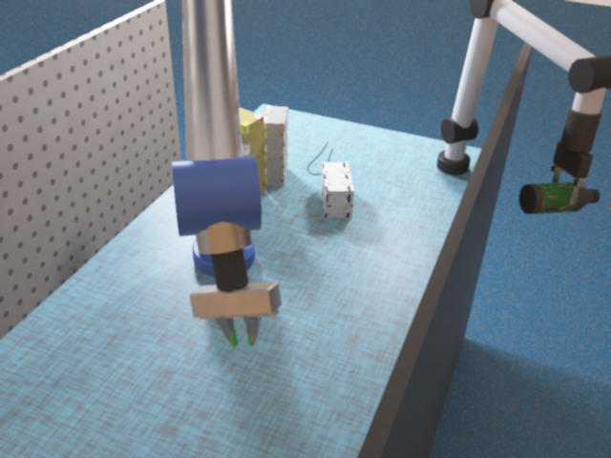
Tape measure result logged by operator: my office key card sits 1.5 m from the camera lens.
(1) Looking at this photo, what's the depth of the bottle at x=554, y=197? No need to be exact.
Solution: 1.28 m
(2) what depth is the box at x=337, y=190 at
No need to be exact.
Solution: 1.45 m
